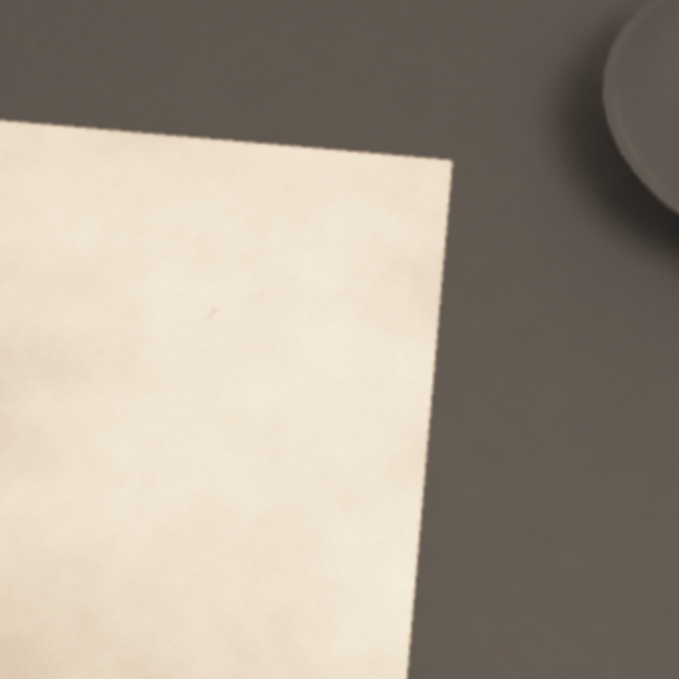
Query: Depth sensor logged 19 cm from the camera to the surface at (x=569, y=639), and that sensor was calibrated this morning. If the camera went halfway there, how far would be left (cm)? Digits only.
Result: 9.5
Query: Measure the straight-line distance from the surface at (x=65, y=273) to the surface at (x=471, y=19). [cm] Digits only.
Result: 12.2
